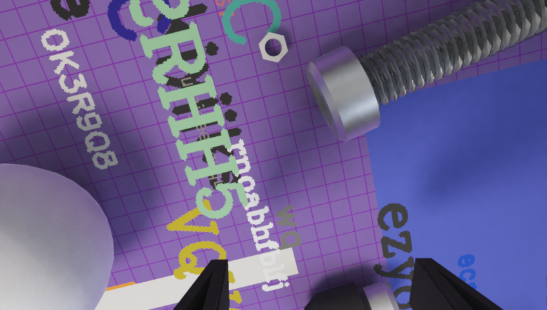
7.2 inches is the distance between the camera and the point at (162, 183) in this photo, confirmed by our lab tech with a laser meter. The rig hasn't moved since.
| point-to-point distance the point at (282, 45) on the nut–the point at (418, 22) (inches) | 2.7 |
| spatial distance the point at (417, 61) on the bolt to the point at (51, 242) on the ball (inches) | 6.3 |
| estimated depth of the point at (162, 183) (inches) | 7.2 |
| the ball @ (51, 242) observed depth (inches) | 4.8 |
